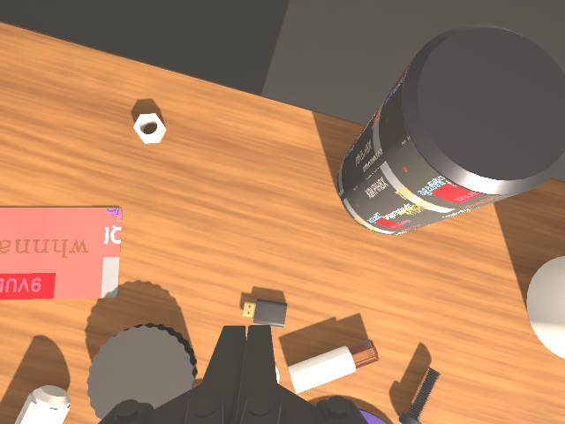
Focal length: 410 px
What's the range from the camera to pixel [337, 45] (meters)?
Its depth is about 1.137 metres.

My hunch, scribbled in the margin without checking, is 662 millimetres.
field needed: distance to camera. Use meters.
Looks like 1.137 metres.

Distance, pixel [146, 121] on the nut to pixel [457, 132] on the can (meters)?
Approximately 0.188 metres.

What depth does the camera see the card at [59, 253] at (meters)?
0.241 metres, roughly.

